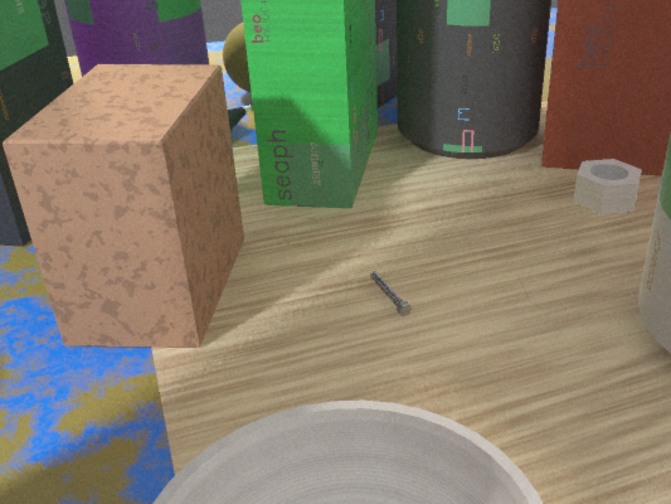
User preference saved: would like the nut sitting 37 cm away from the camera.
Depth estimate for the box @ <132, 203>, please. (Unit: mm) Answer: 216
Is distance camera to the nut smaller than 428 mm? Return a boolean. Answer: true
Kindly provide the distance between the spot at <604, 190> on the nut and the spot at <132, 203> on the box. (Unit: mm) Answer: 191
